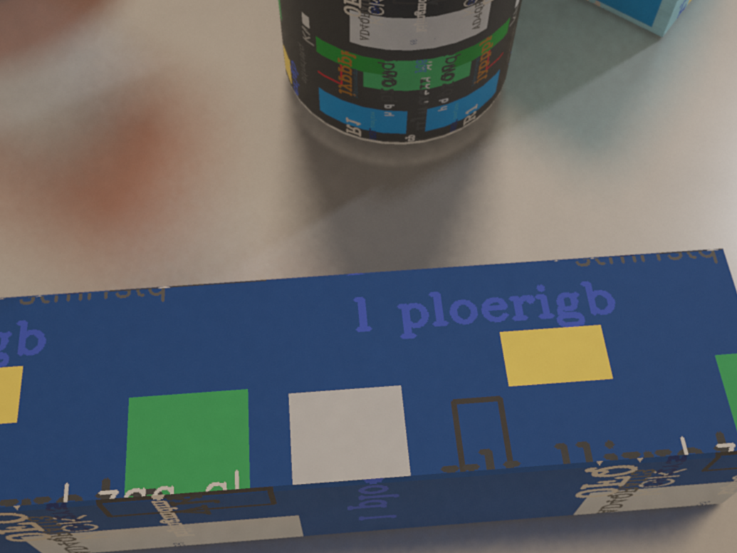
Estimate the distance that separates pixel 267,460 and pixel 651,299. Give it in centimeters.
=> Straight line: 8.6 centimeters.
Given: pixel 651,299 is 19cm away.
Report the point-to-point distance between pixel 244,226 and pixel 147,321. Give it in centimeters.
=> It comes to 6.1 centimeters.
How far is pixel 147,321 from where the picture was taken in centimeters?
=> The depth is 18.7 centimeters.
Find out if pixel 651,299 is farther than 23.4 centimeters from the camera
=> no
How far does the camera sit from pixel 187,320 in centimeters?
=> The camera is 18.7 centimeters from pixel 187,320.
